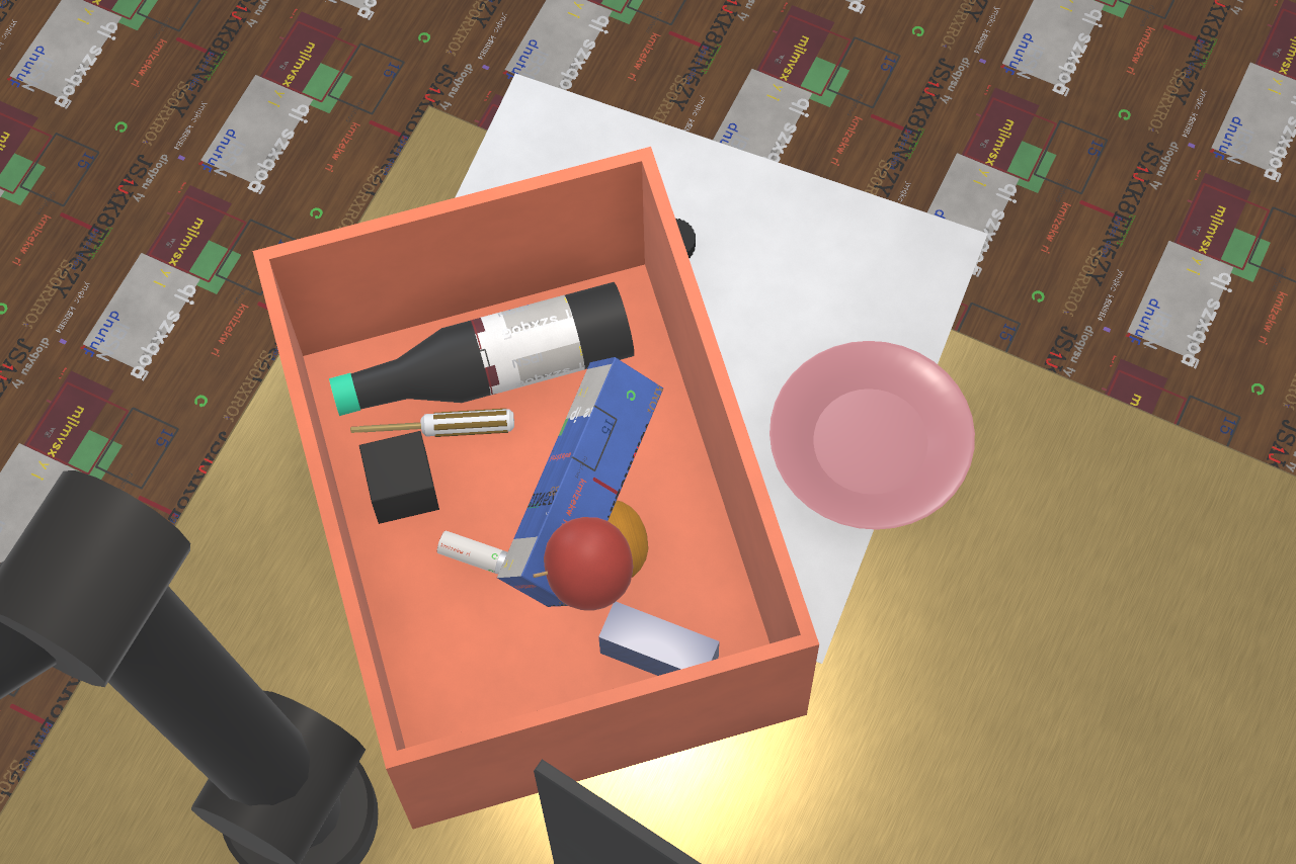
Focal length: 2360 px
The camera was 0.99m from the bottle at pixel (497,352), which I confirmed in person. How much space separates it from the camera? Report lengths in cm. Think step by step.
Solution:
Depth ≈ 99.0 cm, as given
No estimate is needed, so the answer is 99.0 cm.
